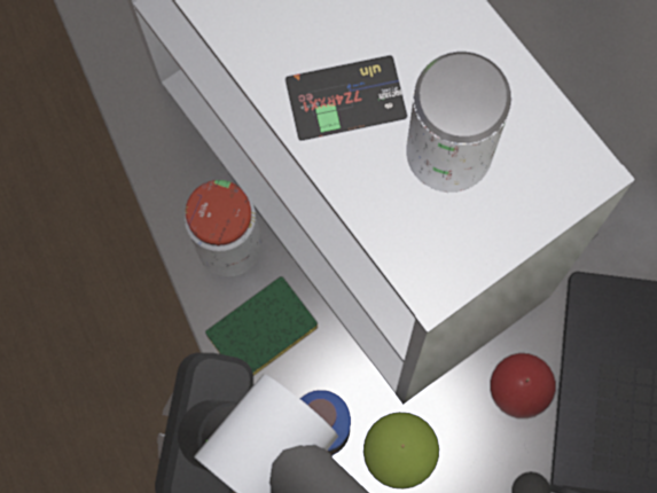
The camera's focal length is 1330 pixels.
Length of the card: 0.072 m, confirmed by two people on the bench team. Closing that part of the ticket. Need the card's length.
0.072 m

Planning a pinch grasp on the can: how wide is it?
About 0.054 m

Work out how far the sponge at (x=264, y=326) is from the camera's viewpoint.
About 1.162 m

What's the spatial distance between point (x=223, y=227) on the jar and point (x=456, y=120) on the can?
About 0.379 m

